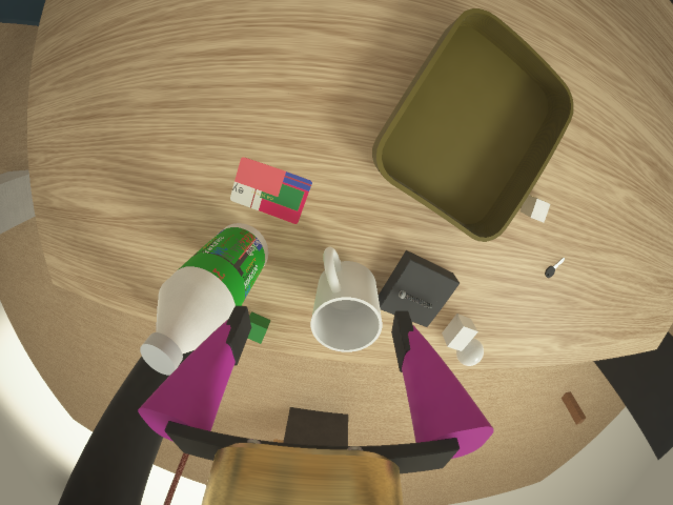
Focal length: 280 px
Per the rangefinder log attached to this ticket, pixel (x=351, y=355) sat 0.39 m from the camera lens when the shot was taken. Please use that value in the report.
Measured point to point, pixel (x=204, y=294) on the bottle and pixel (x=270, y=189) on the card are 0.146 m apart.
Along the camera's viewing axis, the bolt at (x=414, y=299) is 0.306 m out.
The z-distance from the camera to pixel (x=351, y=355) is 0.39 m.
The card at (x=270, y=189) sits 0.294 m from the camera.
